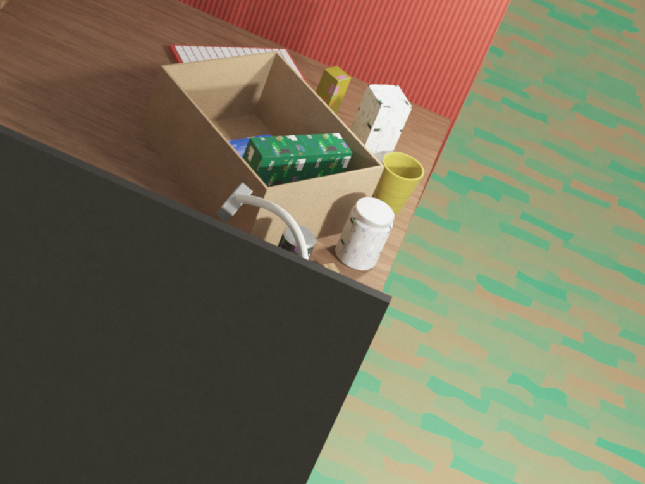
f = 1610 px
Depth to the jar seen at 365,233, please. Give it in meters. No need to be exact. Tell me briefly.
I'd estimate 3.2 m.
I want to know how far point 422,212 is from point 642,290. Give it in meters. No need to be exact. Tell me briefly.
I'd say 0.7 m.
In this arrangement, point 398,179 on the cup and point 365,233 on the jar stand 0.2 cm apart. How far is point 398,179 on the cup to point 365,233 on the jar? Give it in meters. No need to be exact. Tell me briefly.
Roughly 0.2 m. The 0.2 cm figure must have the wrong number or unit.
